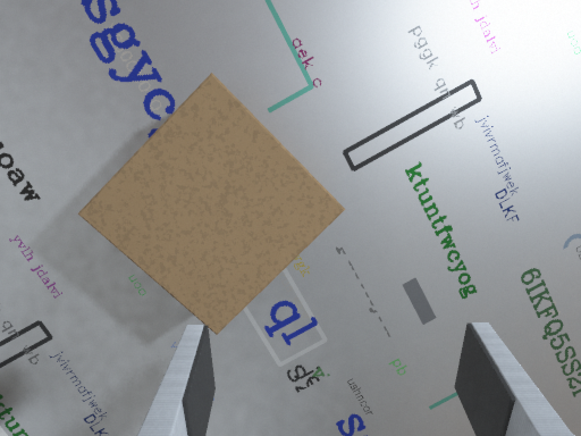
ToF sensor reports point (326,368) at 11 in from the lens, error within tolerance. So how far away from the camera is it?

11 in

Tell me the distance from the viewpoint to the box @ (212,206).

7.8 in

